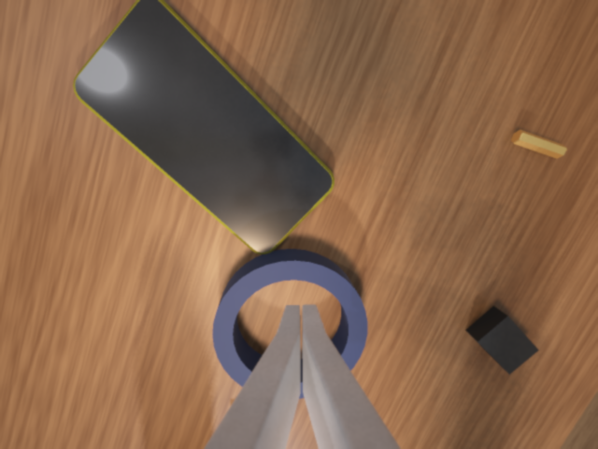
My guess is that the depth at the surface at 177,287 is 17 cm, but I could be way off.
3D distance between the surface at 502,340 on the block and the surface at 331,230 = 15.1 cm.
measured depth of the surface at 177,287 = 21.8 cm.
